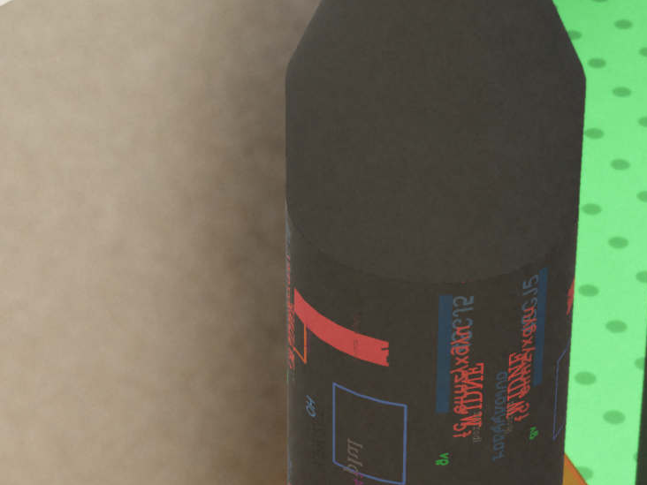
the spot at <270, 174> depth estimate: 835 mm.
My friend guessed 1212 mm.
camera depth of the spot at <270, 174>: 835 mm.
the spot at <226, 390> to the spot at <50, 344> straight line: 83 mm.
